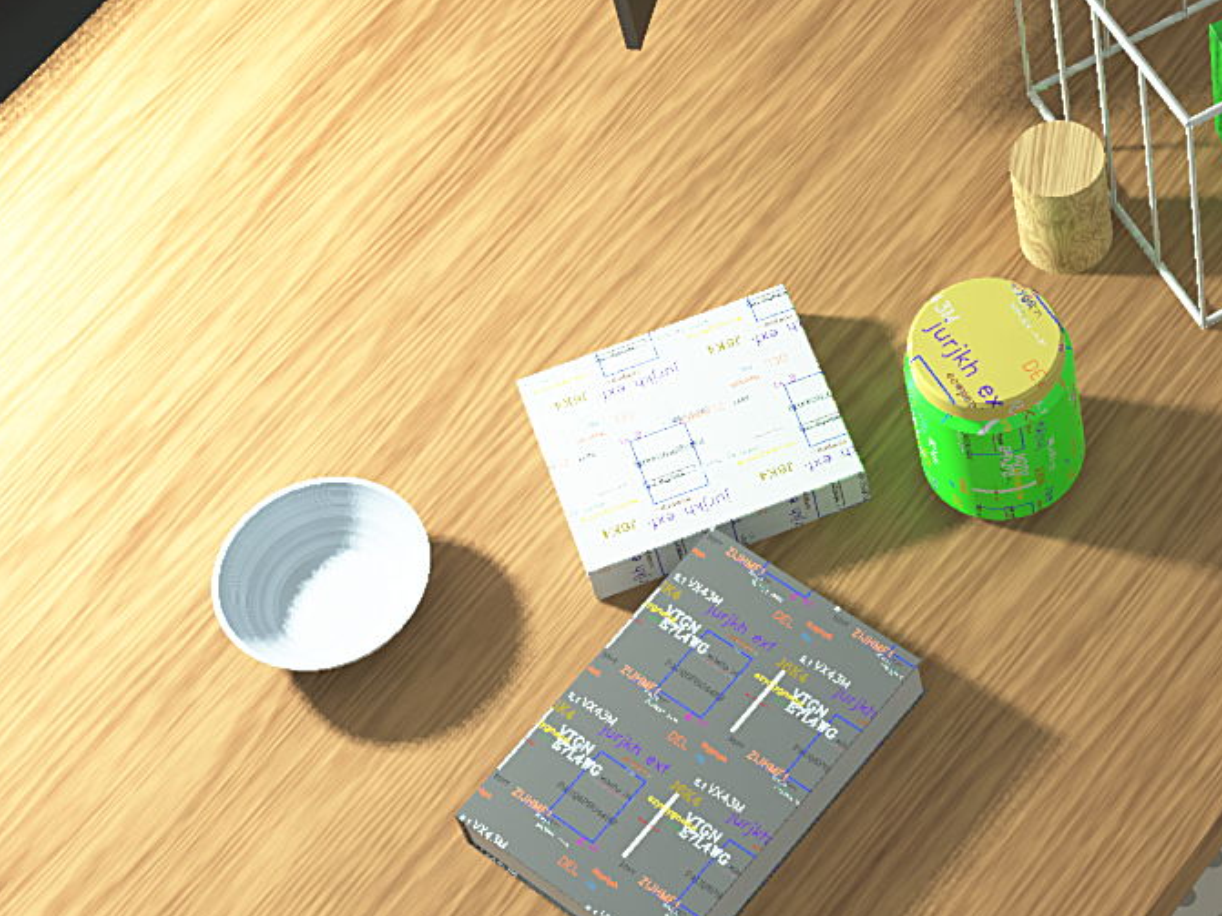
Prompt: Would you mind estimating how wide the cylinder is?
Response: Looks like 5 cm.

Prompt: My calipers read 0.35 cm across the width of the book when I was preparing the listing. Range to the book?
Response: Somewhere near 174 cm.

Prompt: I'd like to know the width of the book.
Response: 0.35 cm can't be right. It looks like about 14 cm.

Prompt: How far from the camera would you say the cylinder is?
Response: It's about 185 cm away.

